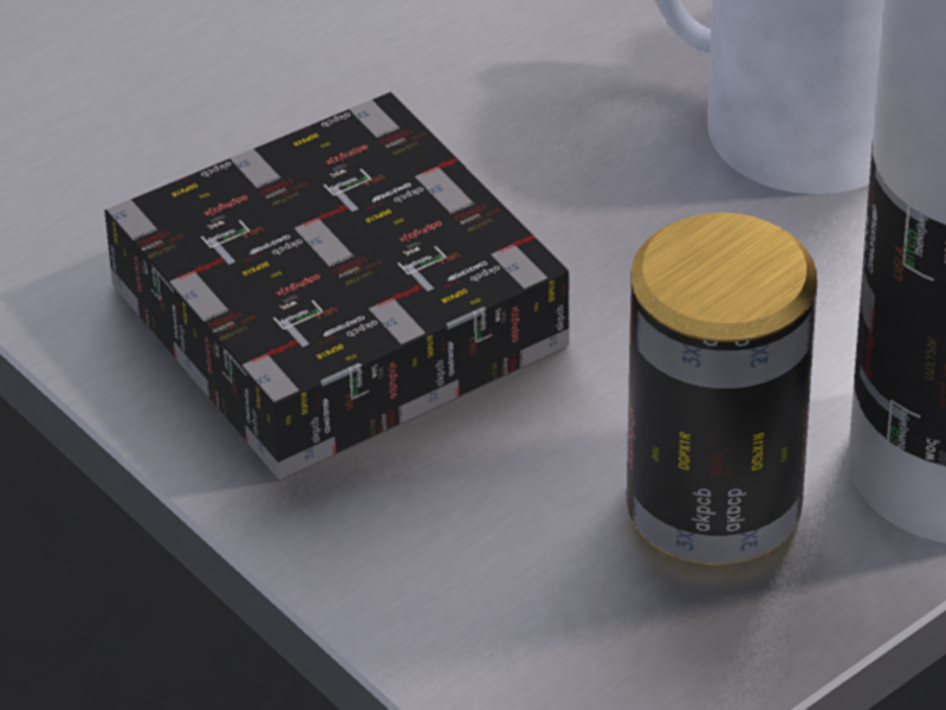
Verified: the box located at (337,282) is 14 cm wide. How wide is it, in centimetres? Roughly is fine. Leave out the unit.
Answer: 14
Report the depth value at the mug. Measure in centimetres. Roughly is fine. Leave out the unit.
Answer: 143
